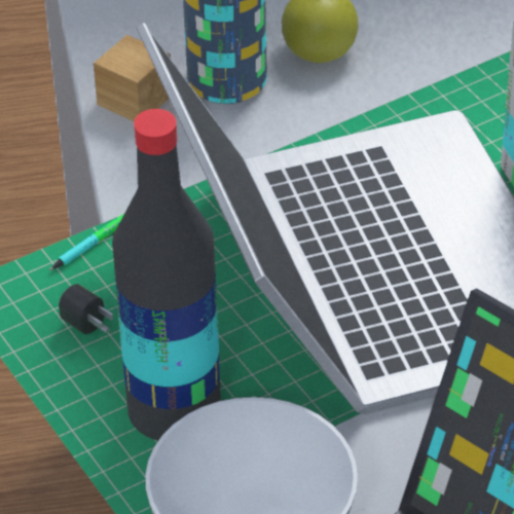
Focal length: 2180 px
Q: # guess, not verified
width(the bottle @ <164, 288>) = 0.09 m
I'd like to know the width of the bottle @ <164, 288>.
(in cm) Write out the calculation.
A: Distance ≈ 161.9 cm
Endpoints: (115, 278), (214, 269)
Size in the image = √((214 - 115)² + (278 - 269)²) = 99 px
Physical size = distance · size in the image / focal length = 161.9 · 99 / 2180 = 7.4 cm
